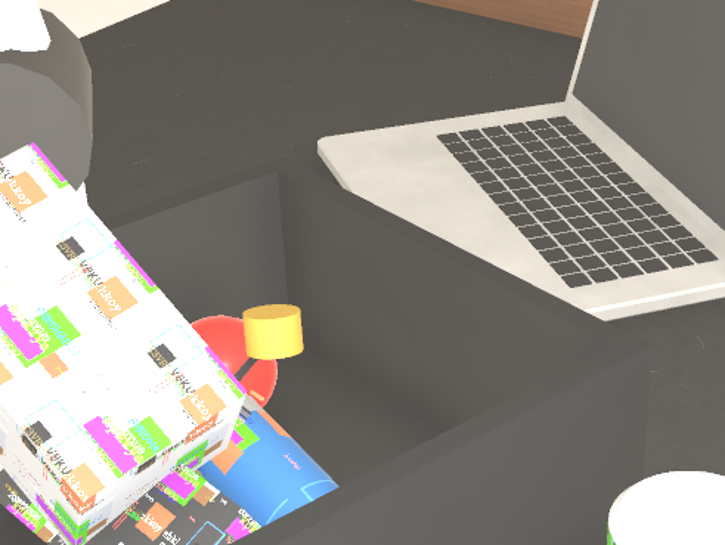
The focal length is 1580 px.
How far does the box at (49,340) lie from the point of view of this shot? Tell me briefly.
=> About 0.712 meters.
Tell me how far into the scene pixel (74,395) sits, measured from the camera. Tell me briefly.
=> 0.702 meters or so.
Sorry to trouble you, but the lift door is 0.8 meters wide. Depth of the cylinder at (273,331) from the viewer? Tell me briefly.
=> Roughly 0.826 meters.
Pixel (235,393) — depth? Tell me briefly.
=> I'd say 0.719 meters.
